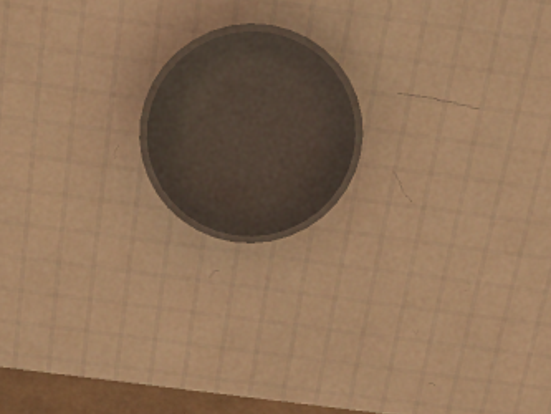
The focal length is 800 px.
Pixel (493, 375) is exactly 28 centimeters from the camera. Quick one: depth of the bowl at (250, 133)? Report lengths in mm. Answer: around 247 mm
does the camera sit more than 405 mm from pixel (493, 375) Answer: no
